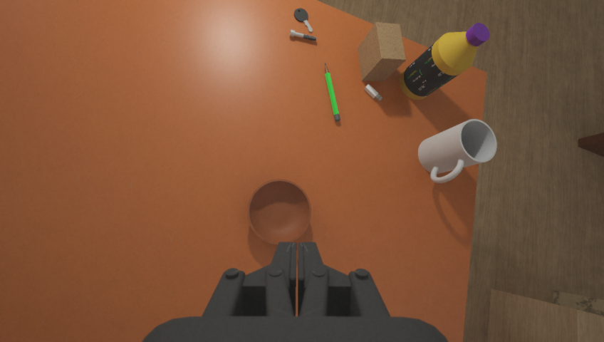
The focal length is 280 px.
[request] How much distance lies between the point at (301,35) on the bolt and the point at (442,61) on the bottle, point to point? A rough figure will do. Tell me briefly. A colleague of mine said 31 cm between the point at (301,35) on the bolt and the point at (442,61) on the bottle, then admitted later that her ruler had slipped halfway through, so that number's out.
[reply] ~25 cm
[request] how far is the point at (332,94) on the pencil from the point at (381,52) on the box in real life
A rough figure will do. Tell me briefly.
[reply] They're about 10 cm apart.
